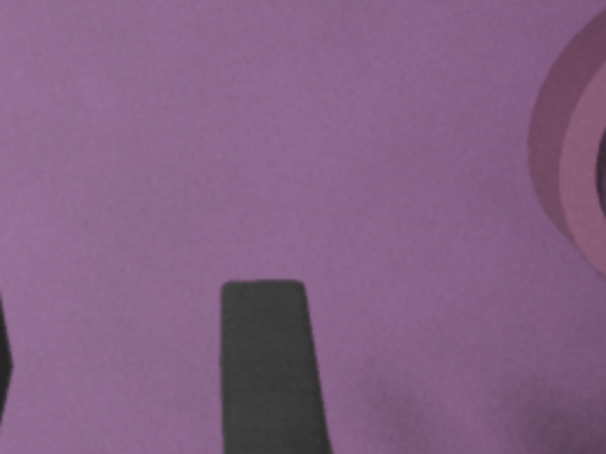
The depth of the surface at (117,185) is 262 millimetres.
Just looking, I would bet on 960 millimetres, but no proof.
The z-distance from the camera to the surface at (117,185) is 262 millimetres.
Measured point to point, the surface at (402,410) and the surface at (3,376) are 227 millimetres apart.
